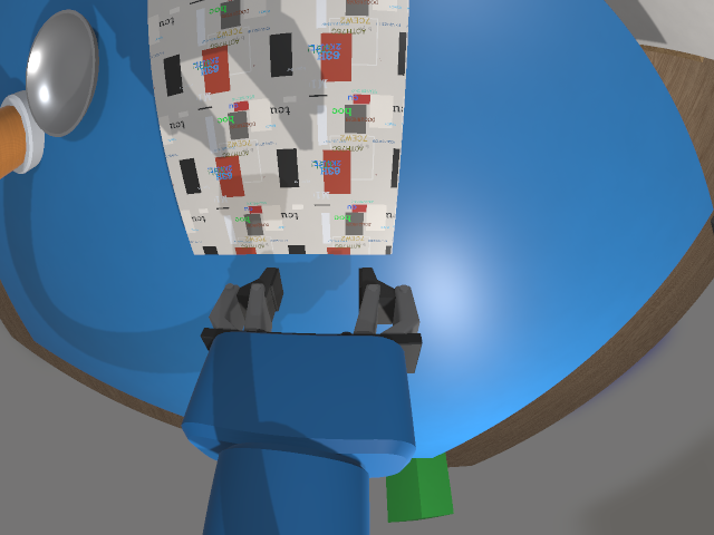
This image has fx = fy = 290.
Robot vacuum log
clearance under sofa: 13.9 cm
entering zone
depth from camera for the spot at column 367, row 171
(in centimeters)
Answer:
approximately 18 cm
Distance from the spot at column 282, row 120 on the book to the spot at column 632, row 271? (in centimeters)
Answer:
approximately 42.5 cm
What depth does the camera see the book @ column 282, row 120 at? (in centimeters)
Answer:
approximately 15.8 cm
